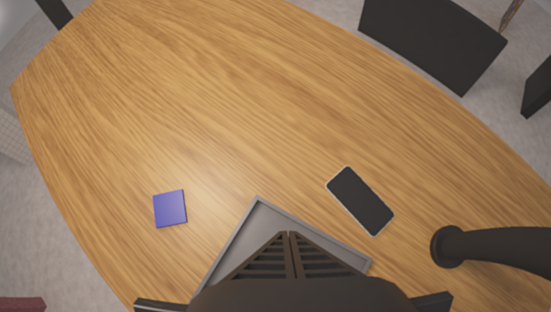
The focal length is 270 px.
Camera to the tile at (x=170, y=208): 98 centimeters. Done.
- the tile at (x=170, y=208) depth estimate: 98 centimeters
